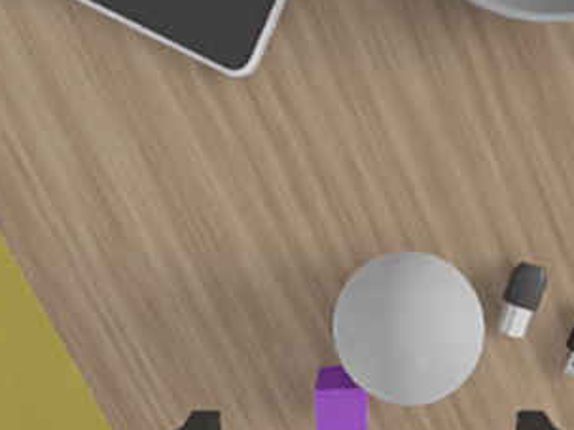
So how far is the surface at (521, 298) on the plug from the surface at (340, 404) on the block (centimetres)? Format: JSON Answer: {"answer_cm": 10.1}
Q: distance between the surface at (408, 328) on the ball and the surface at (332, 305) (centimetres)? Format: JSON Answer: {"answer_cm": 7.4}
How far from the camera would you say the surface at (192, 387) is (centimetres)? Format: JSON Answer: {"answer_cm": 25.9}
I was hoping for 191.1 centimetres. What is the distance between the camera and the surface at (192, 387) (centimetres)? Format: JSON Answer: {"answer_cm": 25.9}
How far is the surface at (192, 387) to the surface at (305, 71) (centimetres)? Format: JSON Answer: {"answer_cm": 17.4}
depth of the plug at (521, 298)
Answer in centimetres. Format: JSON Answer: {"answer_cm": 20.7}
